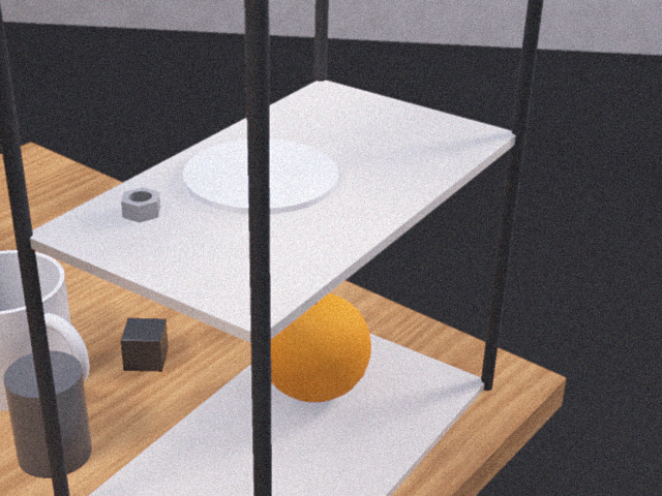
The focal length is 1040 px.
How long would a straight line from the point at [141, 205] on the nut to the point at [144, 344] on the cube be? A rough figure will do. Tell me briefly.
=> Looks like 24cm.
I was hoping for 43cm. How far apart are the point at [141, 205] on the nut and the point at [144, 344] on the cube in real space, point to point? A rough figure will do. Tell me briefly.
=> Roughly 24cm.
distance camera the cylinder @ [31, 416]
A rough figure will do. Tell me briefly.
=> Around 65cm.
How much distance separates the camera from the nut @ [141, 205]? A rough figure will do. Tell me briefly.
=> Maybe 55cm.
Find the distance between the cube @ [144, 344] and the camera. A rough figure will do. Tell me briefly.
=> Somewhere near 76cm.
